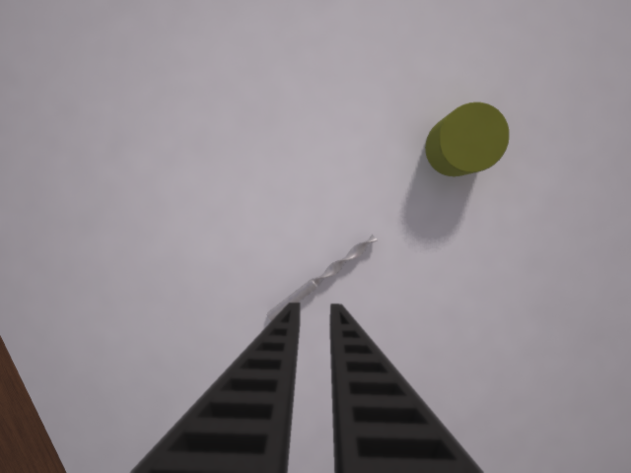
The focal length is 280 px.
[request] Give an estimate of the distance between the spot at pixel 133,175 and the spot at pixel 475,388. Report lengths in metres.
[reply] Approx. 0.264 m
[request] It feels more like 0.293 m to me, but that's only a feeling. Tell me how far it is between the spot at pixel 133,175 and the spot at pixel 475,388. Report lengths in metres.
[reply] Approx. 0.264 m
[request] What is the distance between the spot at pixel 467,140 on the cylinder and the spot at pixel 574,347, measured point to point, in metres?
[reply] Approx. 0.151 m
